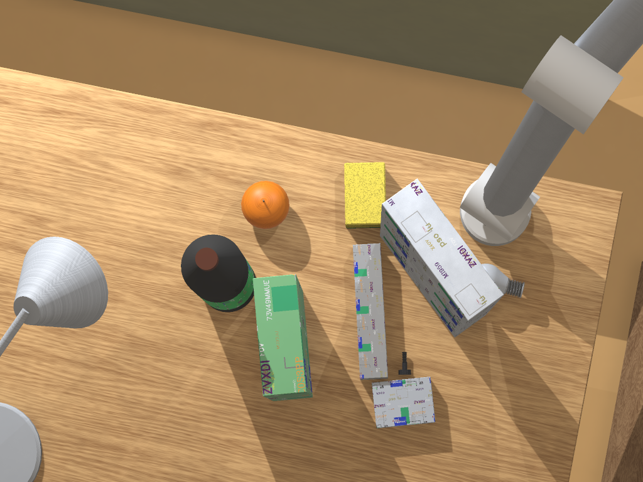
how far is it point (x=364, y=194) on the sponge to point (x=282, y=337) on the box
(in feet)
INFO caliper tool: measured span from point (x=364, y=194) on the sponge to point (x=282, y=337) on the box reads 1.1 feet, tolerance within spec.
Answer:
1.1 feet
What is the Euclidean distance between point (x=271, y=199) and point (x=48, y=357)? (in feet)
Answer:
1.4 feet
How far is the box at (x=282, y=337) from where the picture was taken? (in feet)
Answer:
7 feet
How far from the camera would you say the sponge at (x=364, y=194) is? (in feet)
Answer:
7.7 feet
